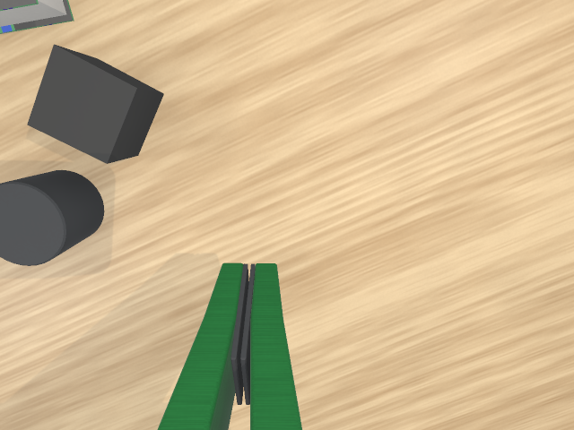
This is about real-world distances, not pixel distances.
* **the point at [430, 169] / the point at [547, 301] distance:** 8.6 cm
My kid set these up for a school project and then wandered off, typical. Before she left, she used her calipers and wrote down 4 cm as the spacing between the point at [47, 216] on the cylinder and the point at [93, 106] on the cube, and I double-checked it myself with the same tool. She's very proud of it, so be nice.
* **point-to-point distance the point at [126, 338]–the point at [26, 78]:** 11.3 cm
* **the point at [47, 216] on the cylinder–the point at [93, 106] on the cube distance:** 4 cm
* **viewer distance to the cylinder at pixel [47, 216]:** 11.7 cm
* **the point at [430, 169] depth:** 14.3 cm
